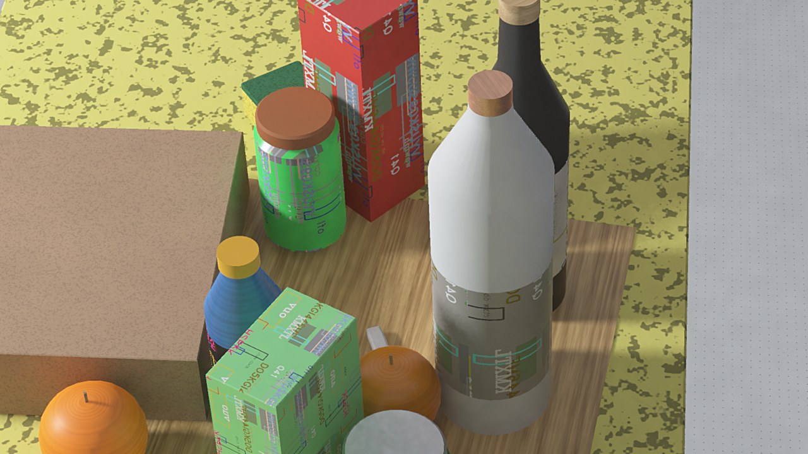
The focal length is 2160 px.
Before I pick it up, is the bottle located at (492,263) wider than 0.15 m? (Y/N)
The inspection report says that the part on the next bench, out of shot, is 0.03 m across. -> N.
